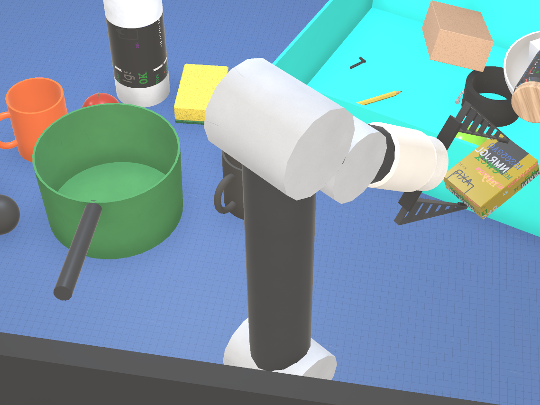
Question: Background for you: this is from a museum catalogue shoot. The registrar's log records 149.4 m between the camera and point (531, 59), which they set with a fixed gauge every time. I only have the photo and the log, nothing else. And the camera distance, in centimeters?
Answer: It looks closer to 149.4 centimetres, so I'd double-check that 149.4 m.

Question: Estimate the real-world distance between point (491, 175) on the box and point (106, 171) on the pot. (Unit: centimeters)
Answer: Around 58.6 centimetres

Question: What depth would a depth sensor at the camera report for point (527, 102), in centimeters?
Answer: Around 135 centimetres

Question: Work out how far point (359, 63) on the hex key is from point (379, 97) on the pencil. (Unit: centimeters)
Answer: Around 9.9 centimetres

